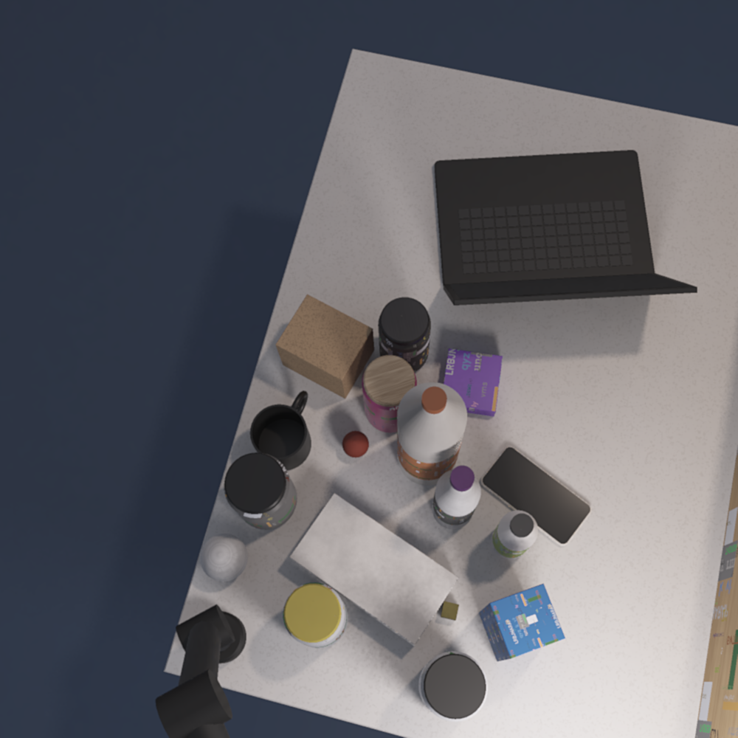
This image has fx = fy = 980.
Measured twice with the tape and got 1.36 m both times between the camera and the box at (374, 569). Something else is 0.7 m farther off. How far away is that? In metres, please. 2.06 m
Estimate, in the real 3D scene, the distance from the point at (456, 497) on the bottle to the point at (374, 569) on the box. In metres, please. ~0.18 m
